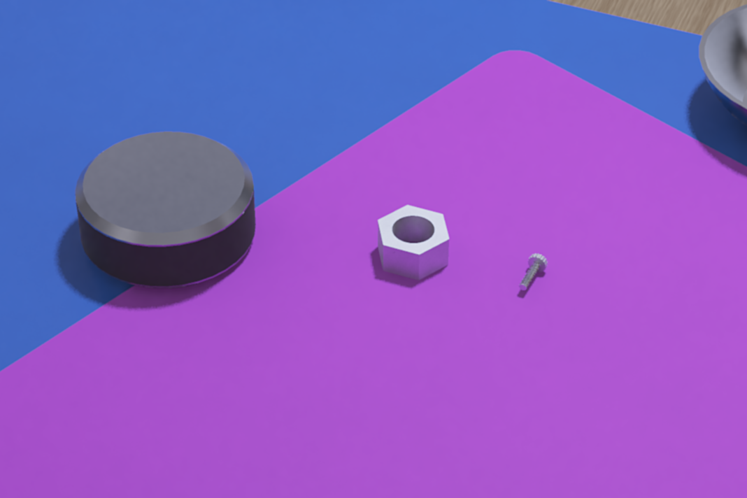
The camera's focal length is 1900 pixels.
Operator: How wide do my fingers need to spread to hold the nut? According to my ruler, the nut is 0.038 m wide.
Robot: 0.038 m
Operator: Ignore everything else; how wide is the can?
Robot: 0.093 m
